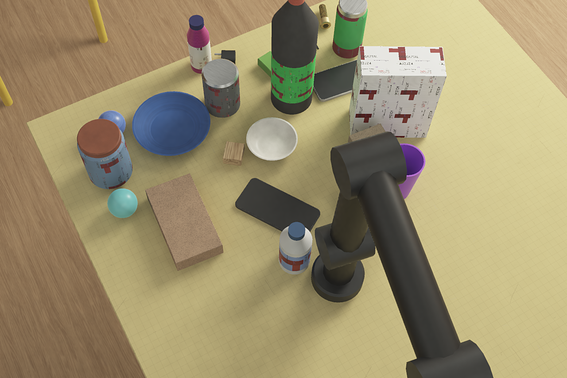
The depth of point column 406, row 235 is 37.2 inches.
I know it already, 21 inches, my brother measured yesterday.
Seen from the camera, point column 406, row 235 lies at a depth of 21 inches.
